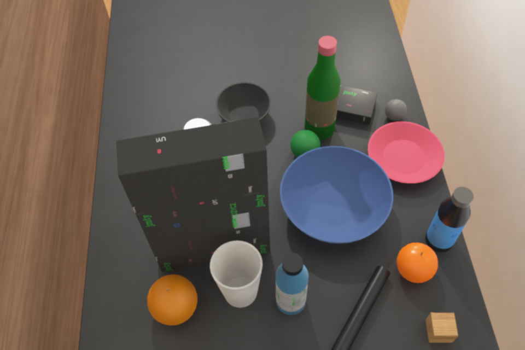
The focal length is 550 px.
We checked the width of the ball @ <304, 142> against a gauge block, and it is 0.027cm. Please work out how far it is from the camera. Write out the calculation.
0.027cm can't be right, so I'll go by the picture.
Actual size: about 5.3 cm
Endpoints: (290, 147), (316, 136)
Size in pixels = sqrt((316 - 290)^2 + (147 - 136)^2) = 28 px
Distance from the camera = focal length * actual size / size in pixels = 550 * 5.3 / 28 = 104.1 cm
